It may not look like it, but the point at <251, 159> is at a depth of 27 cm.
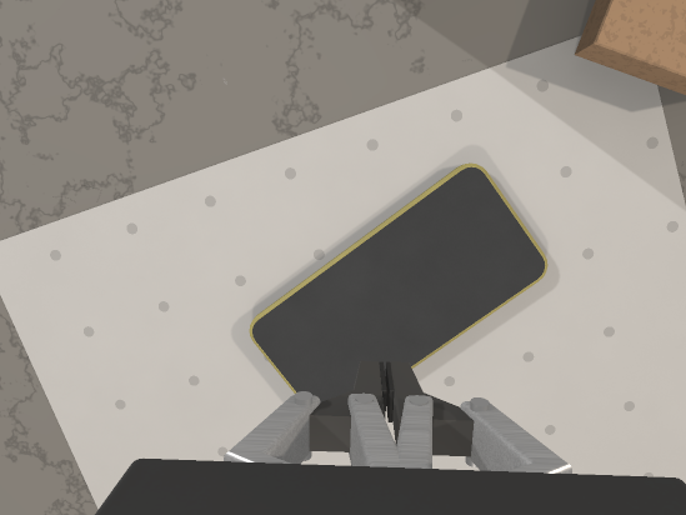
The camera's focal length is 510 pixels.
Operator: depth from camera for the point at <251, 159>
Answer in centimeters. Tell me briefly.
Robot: From what you told me, 27 cm.
